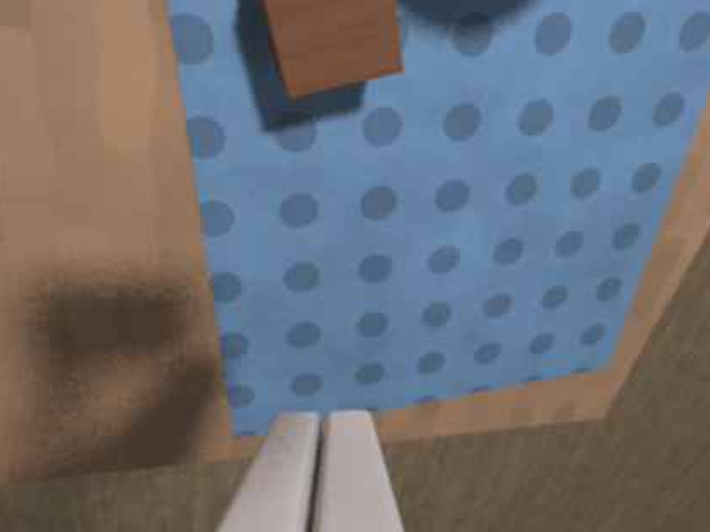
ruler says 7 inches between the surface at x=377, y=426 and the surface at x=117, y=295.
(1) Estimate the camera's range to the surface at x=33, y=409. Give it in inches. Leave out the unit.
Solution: 11
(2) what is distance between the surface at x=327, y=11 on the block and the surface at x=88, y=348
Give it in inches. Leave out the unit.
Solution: 8
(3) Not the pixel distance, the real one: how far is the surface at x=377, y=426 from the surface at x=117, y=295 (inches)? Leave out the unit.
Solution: 7
